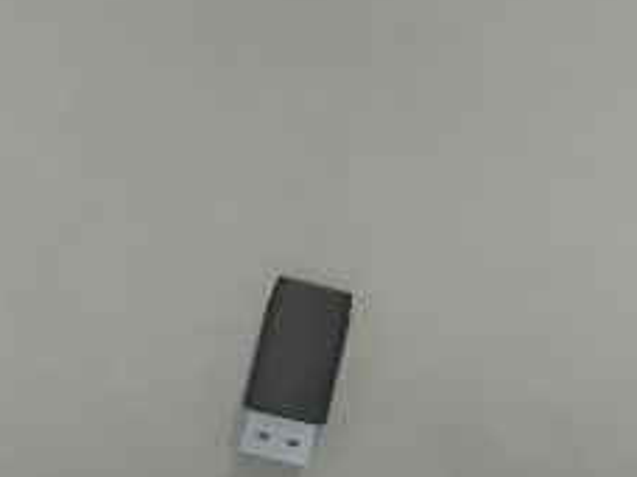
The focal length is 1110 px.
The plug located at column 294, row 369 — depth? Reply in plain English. Looks like 22.4 centimeters.
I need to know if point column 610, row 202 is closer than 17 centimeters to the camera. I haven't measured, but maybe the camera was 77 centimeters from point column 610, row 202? Nope.
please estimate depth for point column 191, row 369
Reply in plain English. About 23.2 centimeters from the camera.
